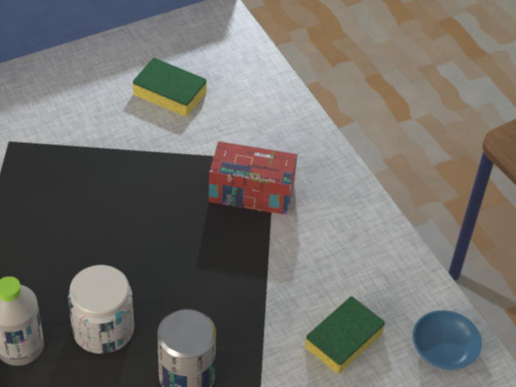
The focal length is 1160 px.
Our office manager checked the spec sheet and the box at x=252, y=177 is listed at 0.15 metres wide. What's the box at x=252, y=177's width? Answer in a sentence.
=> The span of the box at x=252, y=177 from edge to edge is 0.15 metres.
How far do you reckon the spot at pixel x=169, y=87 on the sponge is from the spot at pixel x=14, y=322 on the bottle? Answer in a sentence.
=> Measured point to point, the spot at pixel x=169, y=87 on the sponge and the spot at pixel x=14, y=322 on the bottle are 0.64 metres apart.
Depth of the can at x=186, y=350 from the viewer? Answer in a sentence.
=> The z-distance from the camera to the can at x=186, y=350 is 1.73 metres.
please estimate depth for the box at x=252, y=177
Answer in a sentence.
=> The distance from the camera to the box at x=252, y=177 is 2.02 metres.
